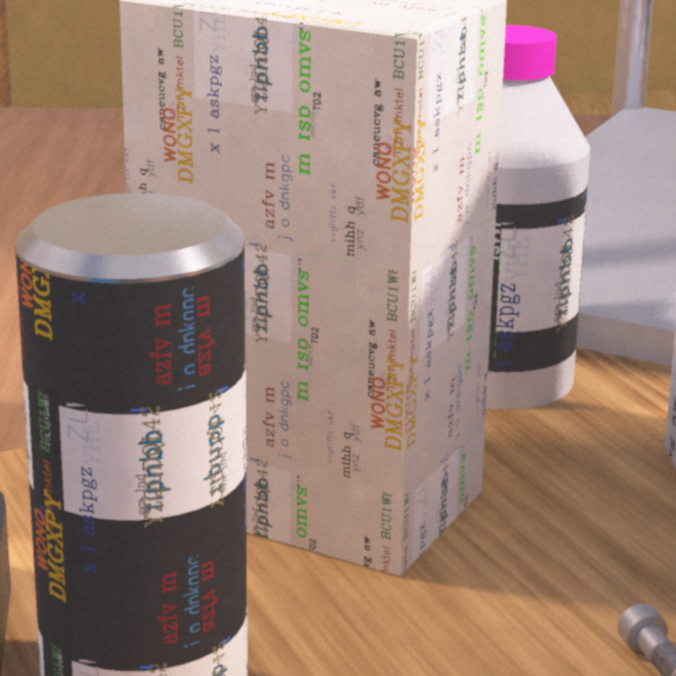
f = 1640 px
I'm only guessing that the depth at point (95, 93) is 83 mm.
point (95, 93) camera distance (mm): 3711
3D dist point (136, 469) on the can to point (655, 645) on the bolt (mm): 158
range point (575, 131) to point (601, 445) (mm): 112
